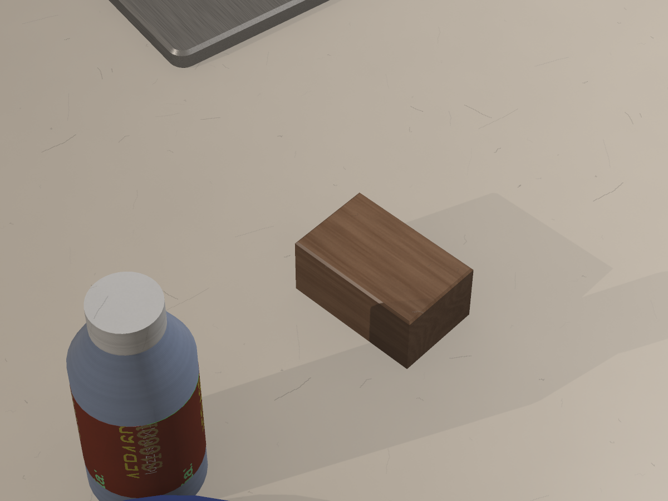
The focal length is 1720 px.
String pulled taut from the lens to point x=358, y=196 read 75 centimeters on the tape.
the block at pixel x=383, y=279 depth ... 72 centimeters
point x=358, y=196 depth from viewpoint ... 75 centimeters
